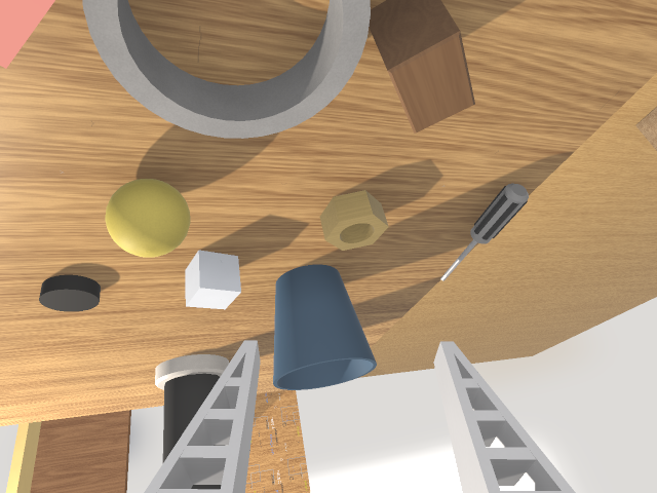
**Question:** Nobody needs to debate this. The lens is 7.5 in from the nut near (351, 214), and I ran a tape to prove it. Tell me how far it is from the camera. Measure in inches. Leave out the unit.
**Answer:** 7.5

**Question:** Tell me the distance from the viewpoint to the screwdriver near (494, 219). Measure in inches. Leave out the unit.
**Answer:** 8.8

